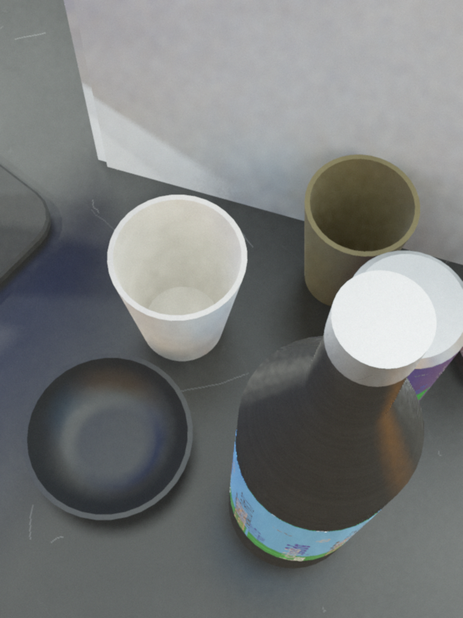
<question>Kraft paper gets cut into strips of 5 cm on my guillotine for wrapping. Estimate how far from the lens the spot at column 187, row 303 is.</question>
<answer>approx. 56.9 cm</answer>
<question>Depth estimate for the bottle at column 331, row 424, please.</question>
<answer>approx. 29.9 cm</answer>
